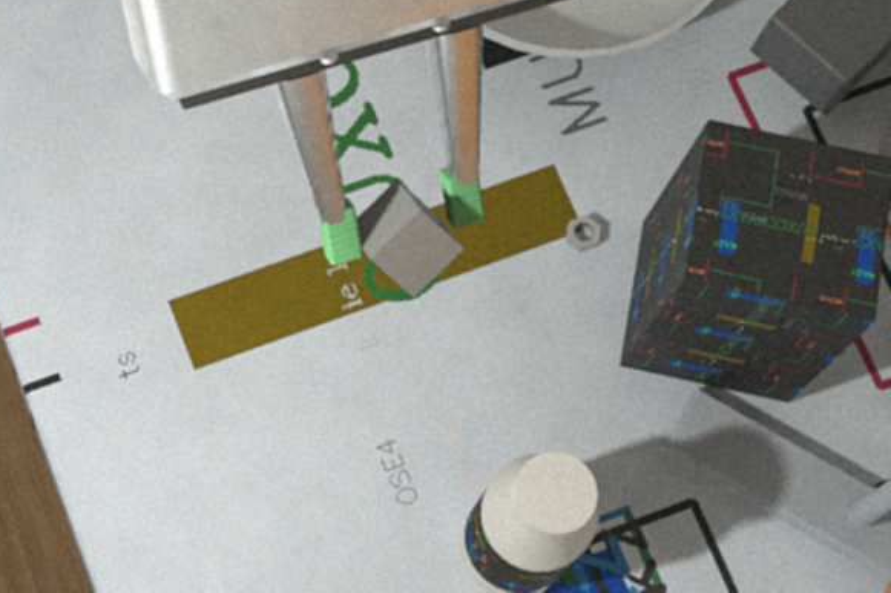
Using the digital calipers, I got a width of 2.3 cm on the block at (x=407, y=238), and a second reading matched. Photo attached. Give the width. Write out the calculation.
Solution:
Physical span = 2.3 cm, as given
So the width is 2.3 cm.
